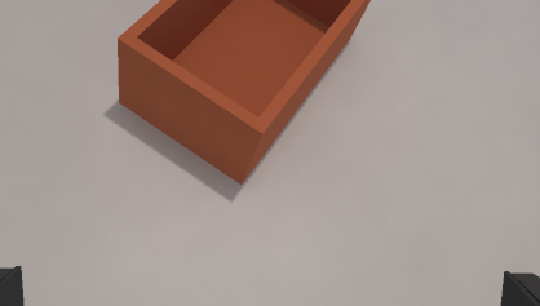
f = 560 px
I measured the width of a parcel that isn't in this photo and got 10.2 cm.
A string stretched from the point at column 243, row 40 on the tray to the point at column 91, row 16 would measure 8 cm.
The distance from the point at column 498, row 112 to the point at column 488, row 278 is 10.1 cm.
